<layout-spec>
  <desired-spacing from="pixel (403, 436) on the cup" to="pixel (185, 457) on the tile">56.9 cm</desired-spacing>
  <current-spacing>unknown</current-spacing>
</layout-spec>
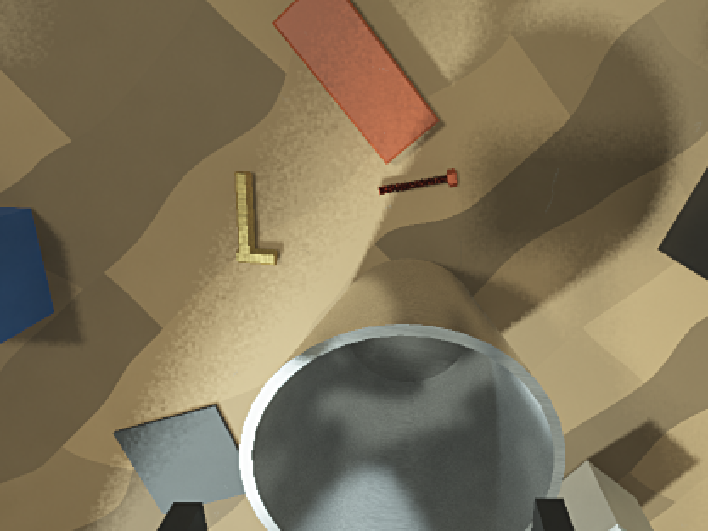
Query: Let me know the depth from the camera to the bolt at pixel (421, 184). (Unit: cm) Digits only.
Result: 19.2
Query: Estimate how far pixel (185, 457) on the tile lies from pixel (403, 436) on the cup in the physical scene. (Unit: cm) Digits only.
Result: 11.8
